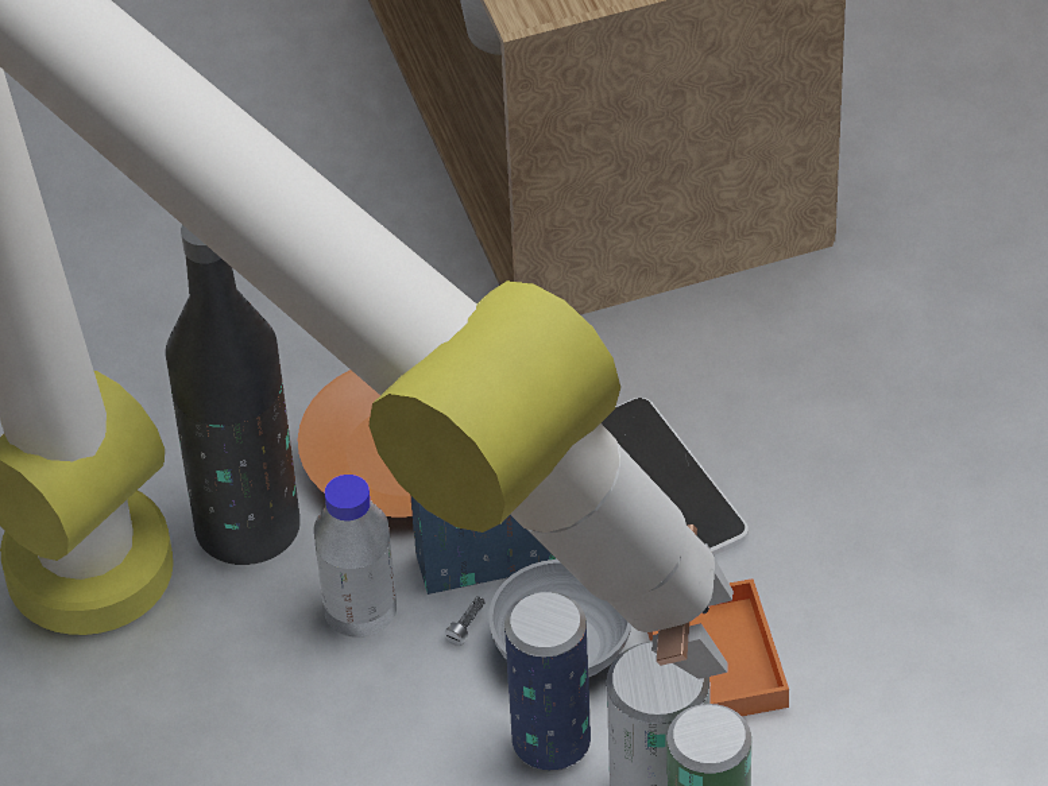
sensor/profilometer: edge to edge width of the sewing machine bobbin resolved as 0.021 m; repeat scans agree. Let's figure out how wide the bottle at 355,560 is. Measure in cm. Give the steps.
Depth ≈ 242.3 cm
Endpoints: (317, 559), (390, 551)
Size in pixels = √((390 − 317)² + (559 − 551)²) = 73 px
Focal length ≈ 3570 px
Actual size = depth × size in pixels ÷ focal length = 242.3 × 73 ÷ 3570 = 5.0 cm
